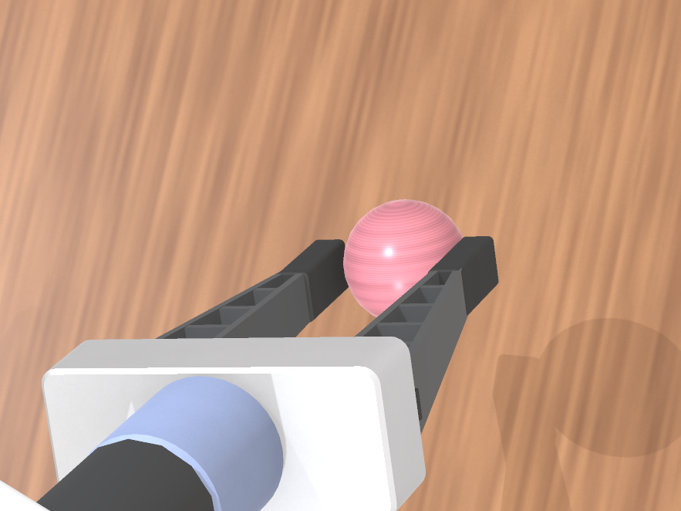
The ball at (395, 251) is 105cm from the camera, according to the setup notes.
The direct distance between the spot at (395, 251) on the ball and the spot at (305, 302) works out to 3.1cm.
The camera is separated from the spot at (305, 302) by 104.6cm.
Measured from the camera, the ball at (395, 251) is 105cm away.
